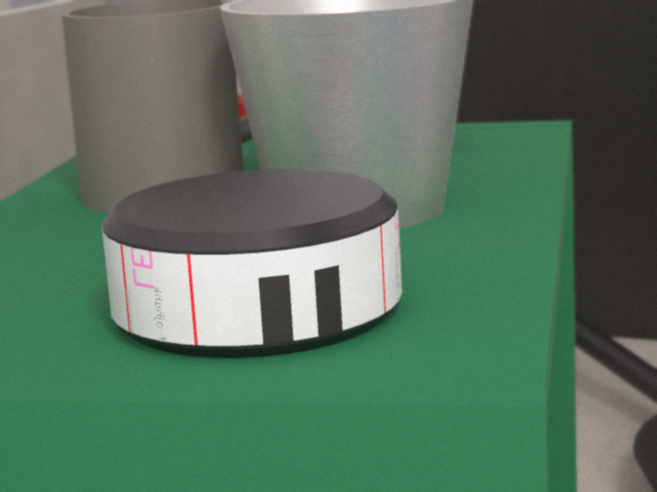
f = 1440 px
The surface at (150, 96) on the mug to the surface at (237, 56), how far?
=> approximately 5.1 cm
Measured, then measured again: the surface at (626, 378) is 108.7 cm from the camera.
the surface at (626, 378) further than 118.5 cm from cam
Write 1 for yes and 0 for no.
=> 0
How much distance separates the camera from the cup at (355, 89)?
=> approximately 48.6 cm
